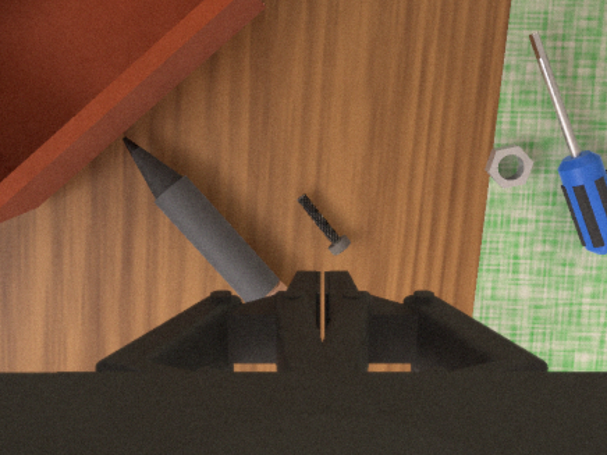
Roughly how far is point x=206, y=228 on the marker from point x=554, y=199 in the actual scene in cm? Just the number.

14.7

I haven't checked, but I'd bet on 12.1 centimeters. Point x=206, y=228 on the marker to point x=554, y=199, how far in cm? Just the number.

14.7

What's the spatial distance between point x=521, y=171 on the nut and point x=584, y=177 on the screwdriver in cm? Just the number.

2.4

